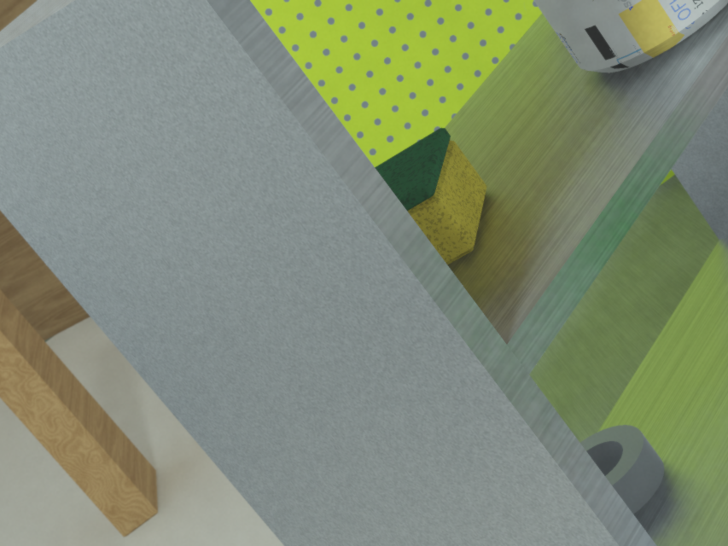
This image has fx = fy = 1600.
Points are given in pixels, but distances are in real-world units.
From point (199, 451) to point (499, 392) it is 2810 mm.
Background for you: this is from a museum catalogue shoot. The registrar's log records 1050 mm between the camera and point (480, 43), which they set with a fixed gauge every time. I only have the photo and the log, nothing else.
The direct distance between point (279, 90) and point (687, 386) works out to 389 mm.
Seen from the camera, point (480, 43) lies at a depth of 1050 mm.
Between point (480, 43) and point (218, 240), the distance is 512 mm.
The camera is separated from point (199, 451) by 3307 mm.
